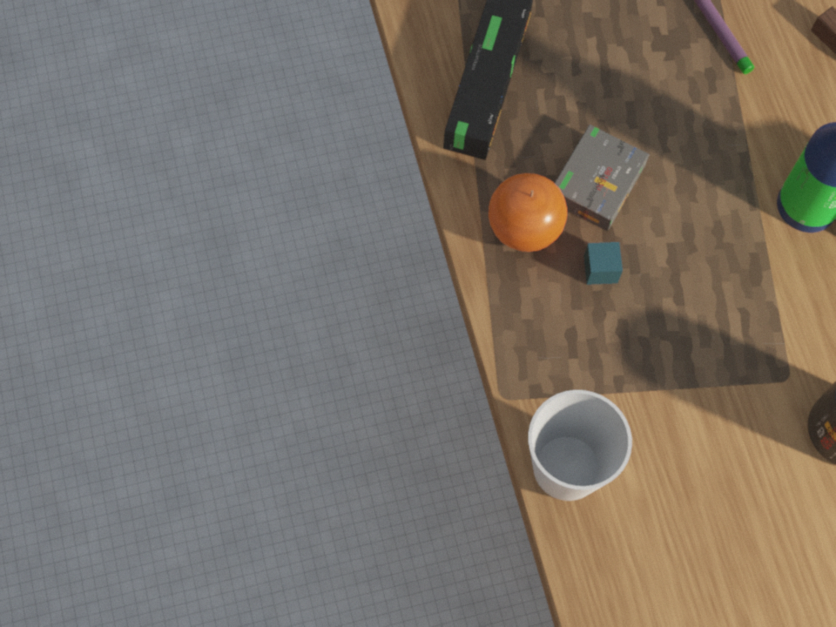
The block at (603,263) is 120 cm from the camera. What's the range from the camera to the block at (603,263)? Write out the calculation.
Depth = 120.0 cm, as given
Answer: 120.0 cm
